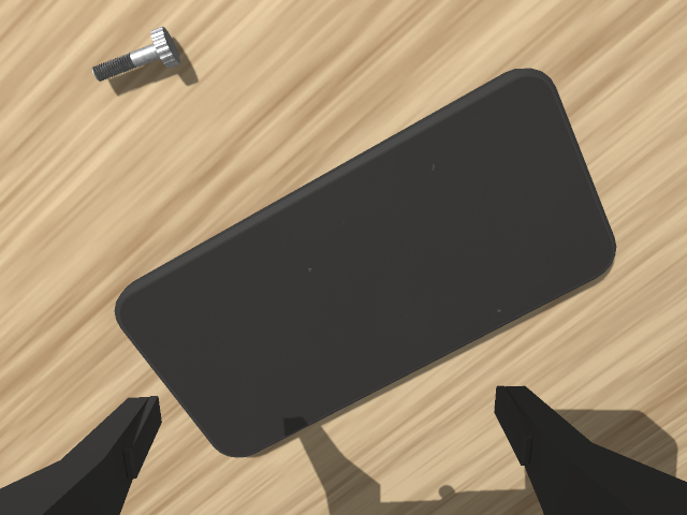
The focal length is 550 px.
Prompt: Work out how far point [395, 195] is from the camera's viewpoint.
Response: About 15.5 cm

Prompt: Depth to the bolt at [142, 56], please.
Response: About 14 cm

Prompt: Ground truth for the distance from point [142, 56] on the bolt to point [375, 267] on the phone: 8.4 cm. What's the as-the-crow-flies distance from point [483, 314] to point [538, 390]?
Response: About 4.2 cm

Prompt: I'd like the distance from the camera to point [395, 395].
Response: About 18.6 cm

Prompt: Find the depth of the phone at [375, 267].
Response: About 16.2 cm

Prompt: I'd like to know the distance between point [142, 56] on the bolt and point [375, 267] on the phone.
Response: 8.4 cm

